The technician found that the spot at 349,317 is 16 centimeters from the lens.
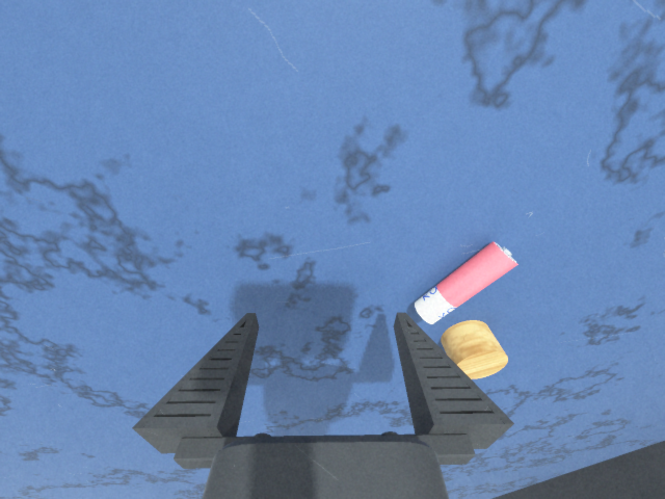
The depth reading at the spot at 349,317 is 16 centimeters.
